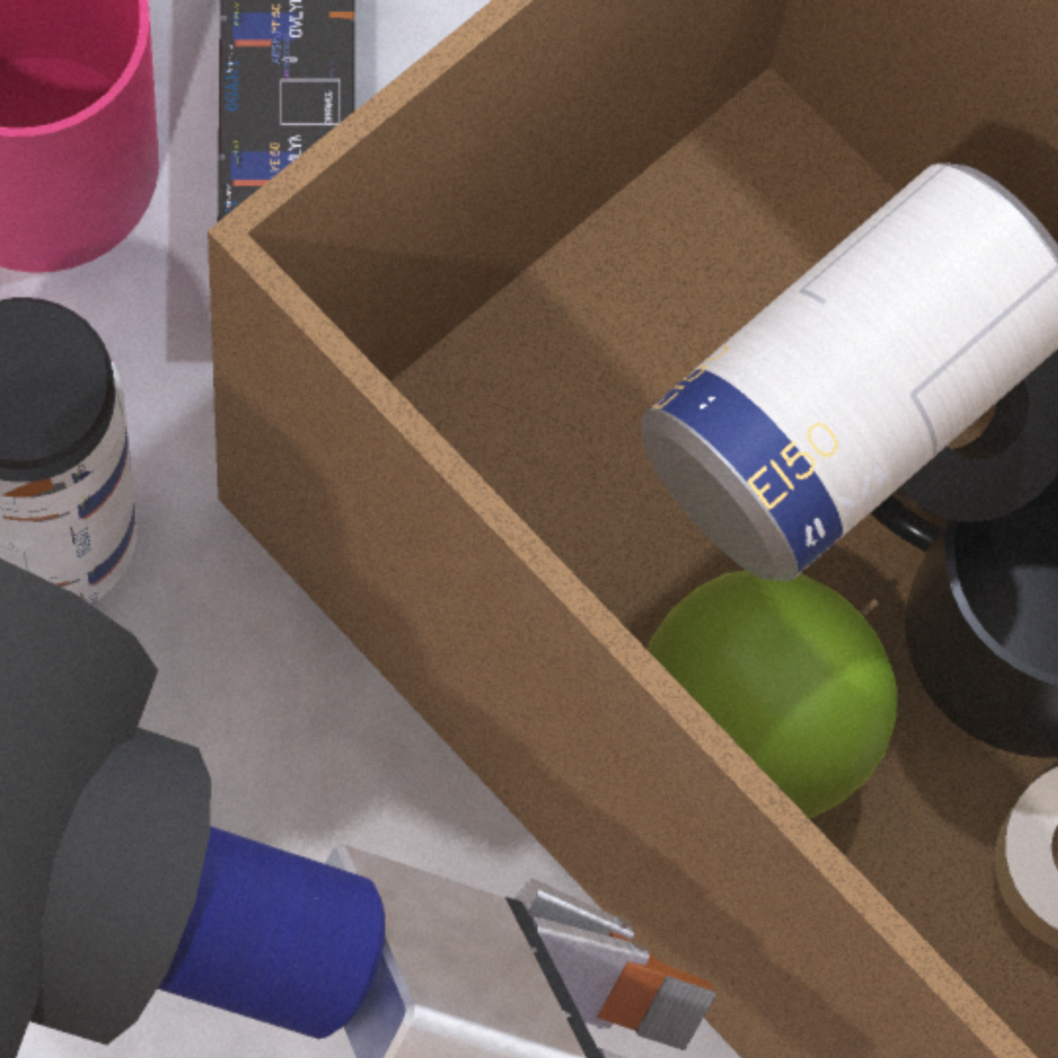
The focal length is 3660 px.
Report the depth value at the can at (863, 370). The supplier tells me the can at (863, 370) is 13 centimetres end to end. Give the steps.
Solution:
Physical span = 13.0 cm (your figure)
Opposite edges: (691, 519), (1035, 220)
Span in pixels = √((1035 − 691)² + (519 − 220)²) = 456 px
Distance = focal length × physical span / span in pixels = 3660 × 13.0 / 456 = 104.3 cm
